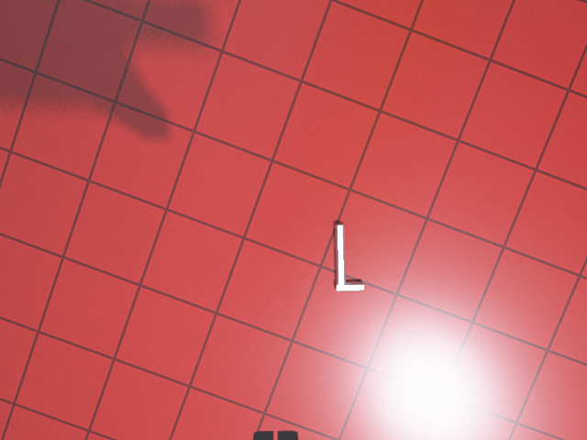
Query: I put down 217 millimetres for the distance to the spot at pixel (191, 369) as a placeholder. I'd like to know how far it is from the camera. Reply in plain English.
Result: I'd say 259 millimetres.
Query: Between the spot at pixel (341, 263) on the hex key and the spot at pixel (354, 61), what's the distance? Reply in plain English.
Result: Just about 98 millimetres.
